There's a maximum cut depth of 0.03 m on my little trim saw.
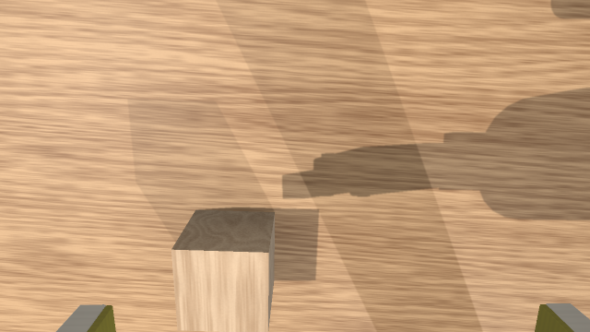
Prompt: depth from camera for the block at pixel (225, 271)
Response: Around 0.156 m.

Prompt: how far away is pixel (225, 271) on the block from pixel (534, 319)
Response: Around 0.162 m.

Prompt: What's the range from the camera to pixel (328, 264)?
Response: Around 0.197 m.

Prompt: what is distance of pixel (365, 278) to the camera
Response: Around 0.199 m.

